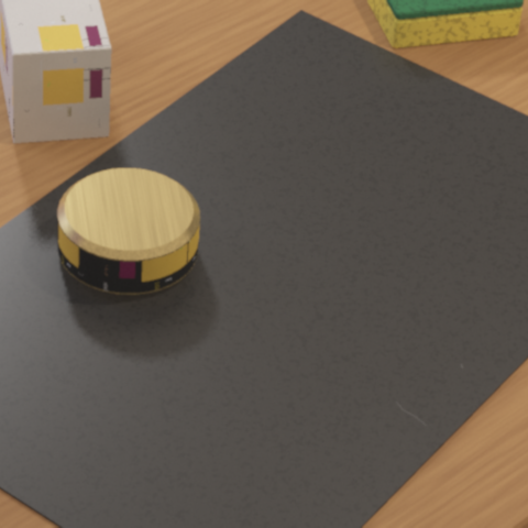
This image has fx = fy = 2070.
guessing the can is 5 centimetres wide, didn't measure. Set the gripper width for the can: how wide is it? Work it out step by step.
Depth: about 122.0 cm
Edges: (57, 231), (198, 231)
Size in the image = 198 - 57 = 141 px
True size = depth * size in the image / focal length = 122.0 * 141 / 2070 = 8.3 cm
